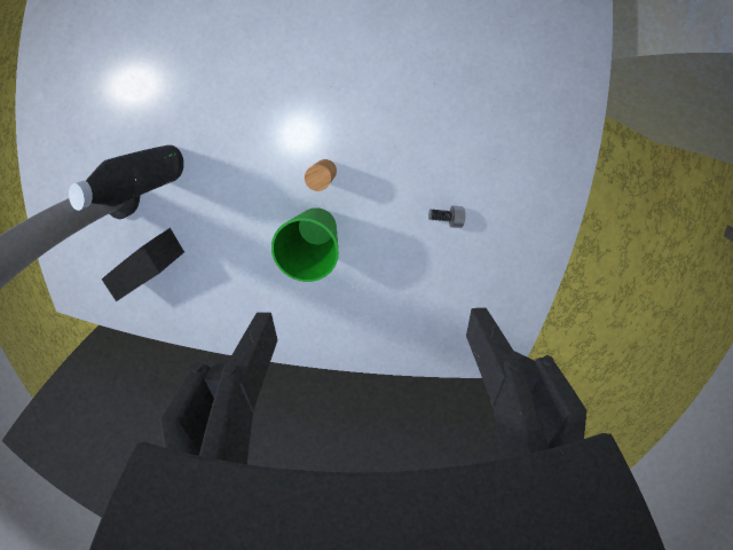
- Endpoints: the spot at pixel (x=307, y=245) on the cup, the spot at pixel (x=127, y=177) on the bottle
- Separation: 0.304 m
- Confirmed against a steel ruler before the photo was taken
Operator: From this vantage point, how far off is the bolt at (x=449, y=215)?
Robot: 0.464 m
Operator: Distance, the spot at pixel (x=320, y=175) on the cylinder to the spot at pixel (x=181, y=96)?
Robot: 0.299 m
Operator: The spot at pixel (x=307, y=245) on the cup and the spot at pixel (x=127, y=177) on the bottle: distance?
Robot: 0.304 m
